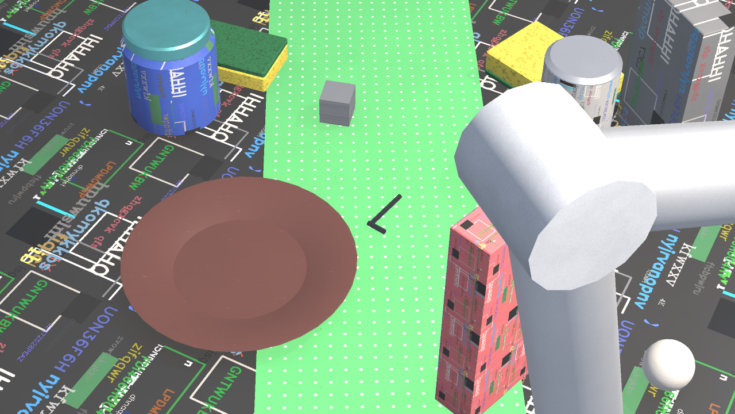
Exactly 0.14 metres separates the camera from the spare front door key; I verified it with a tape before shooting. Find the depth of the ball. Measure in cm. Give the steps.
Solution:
Physical size ≈ 3.9 cm
Opposite edges: (642, 365), (695, 365)
Size in the image = 695 - 642 = 53 px
Focal length ≈ 1300 px
Depth = focal length * physical size / size in the image = 1300 * 3.9 / 53 = 95.7 cm
